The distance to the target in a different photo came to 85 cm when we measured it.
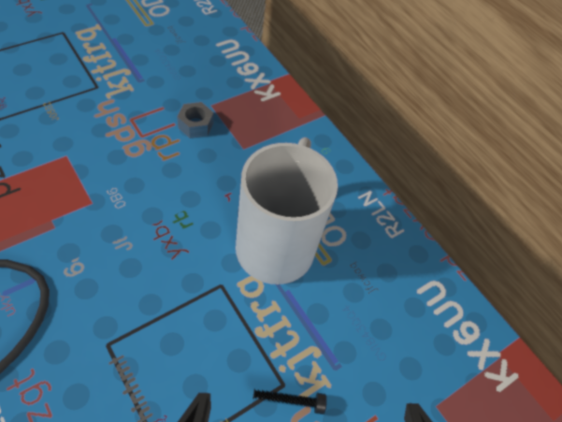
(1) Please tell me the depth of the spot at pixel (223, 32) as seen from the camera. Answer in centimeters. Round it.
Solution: 62
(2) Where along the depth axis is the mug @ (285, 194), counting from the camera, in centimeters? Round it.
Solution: 45
